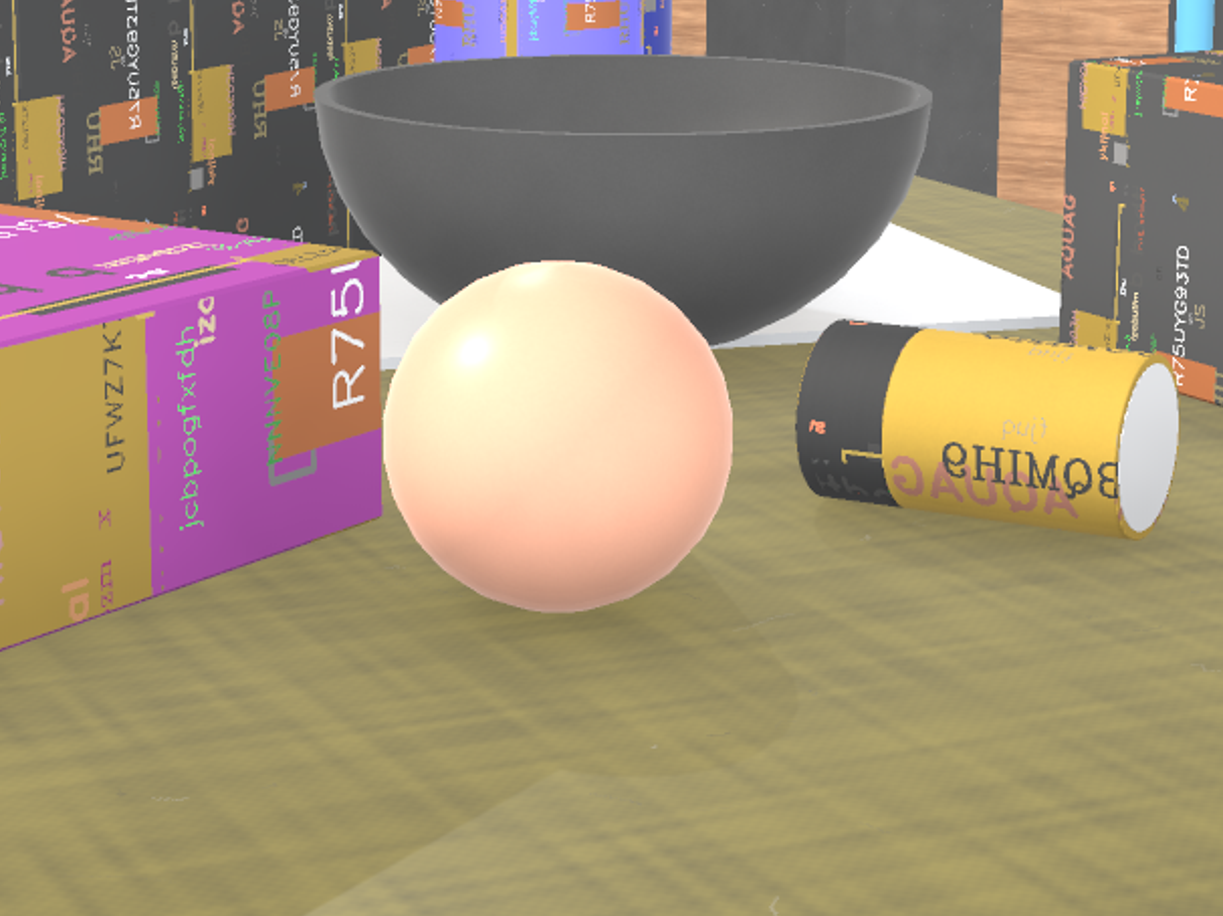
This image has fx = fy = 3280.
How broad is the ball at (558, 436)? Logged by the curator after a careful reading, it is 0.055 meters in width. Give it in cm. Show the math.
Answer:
Physical size: about 5.5 cm (your figure)
So the width is 5.5 cm.
